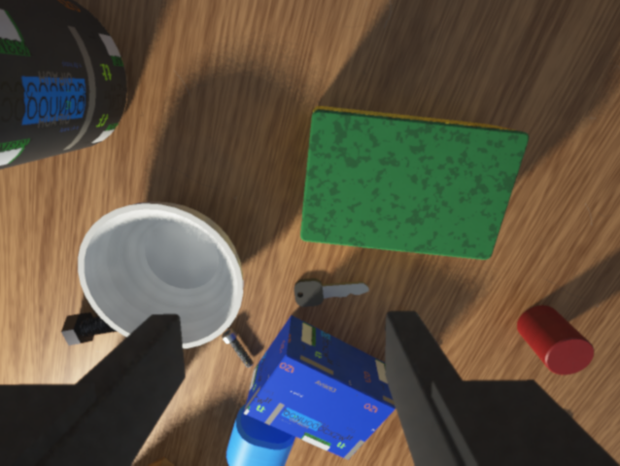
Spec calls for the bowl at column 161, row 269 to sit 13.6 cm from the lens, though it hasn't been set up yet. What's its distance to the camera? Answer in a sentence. The distance from the camera to the bowl at column 161, row 269 is 22.3 cm.
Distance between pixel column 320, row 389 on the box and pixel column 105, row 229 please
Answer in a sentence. A straight line from pixel column 320, row 389 on the box to pixel column 105, row 229 would be 14.7 cm long.
